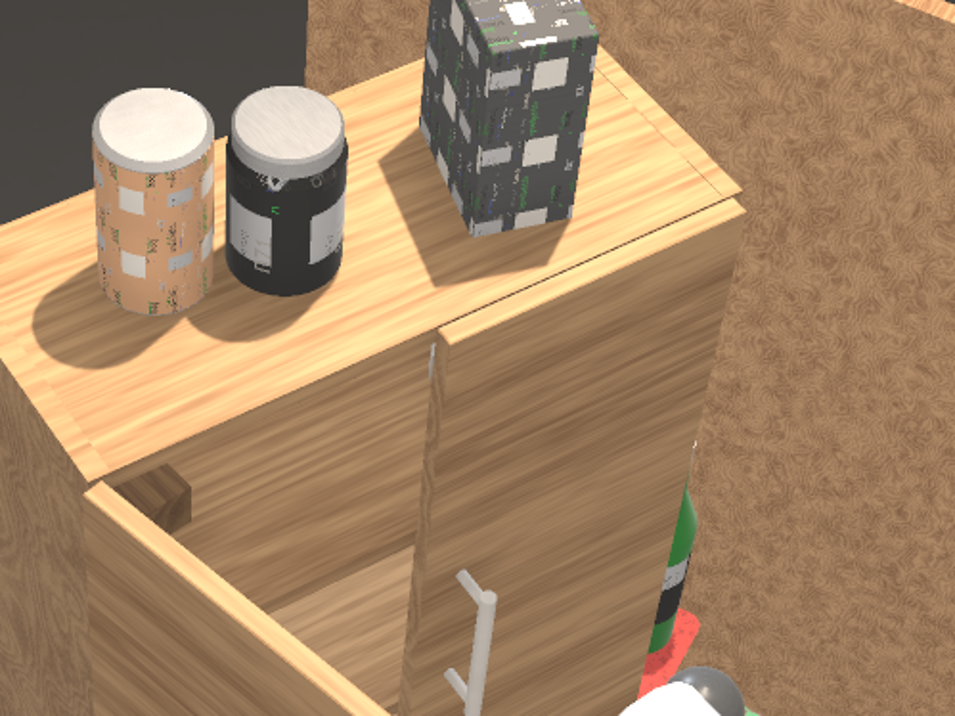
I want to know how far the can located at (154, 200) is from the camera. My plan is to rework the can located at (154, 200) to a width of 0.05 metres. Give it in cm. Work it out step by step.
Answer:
Real size ≈ 6.4 cm
Opposite edges: (96, 201), (213, 201)
Apparent size = 213 − 96 = 117 px
Focal length ≈ 2600 px
Depth = focal length × real size ÷ apparent size = 2600 × 6.4 ÷ 117 = 142.2 cm
